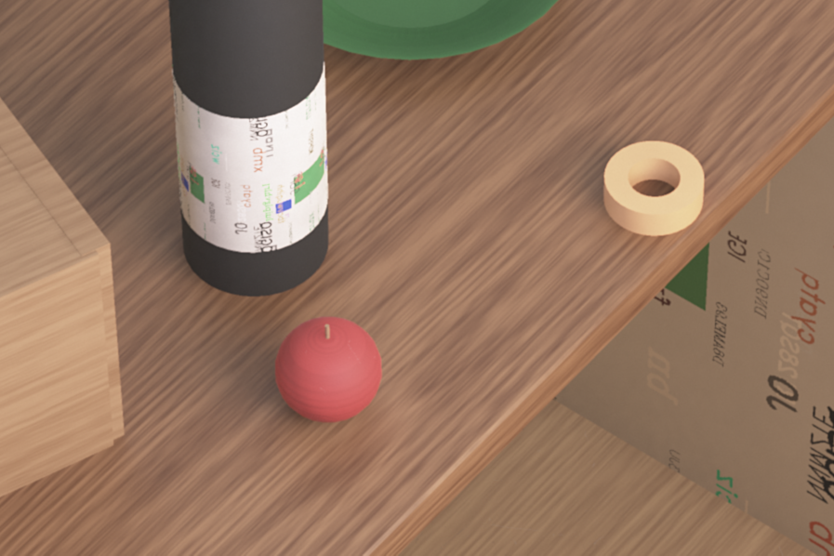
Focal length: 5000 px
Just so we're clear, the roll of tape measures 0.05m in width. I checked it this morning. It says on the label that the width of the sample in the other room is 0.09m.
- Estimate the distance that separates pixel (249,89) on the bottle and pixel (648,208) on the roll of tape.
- 0.24m.
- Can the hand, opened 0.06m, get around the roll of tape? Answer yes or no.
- Yes.
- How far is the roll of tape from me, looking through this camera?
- 2.52m.
